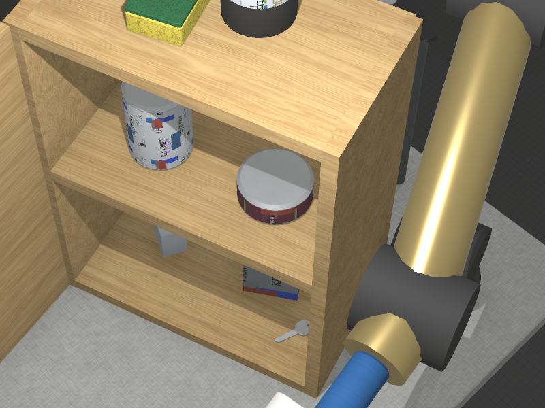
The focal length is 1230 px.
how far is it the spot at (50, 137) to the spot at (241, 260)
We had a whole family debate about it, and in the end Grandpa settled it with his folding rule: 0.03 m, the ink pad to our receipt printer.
The vector from the spot at (50, 137) to the spot at (241, 260) has a length of 0.25 m.

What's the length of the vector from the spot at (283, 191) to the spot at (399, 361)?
In the real scene, the spot at (283, 191) and the spot at (399, 361) are separated by 0.27 m, point to point.

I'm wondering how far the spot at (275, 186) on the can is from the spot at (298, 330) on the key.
The segment joining the spot at (298, 330) on the key and the spot at (275, 186) on the can has a length of 0.27 m.

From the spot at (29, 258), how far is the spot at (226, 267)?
From the spot at (29, 258) to the spot at (226, 267) it is 0.27 m.

